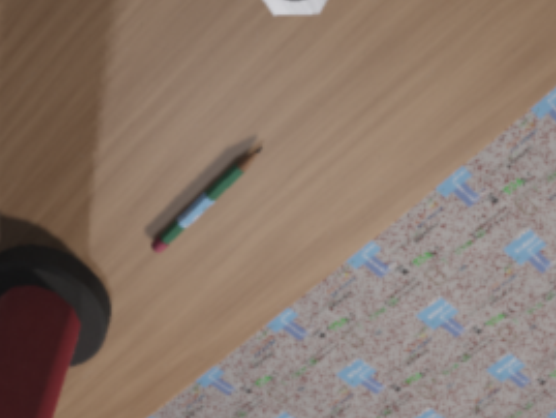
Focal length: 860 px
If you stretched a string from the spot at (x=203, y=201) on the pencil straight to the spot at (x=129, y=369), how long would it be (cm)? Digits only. 15.5
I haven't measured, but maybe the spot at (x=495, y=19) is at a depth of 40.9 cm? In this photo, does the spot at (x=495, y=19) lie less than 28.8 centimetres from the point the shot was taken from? No
